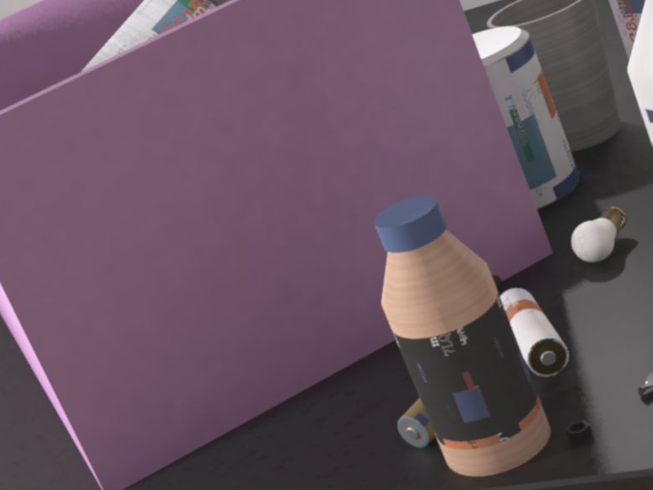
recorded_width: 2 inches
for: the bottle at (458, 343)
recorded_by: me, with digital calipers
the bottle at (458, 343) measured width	2 inches
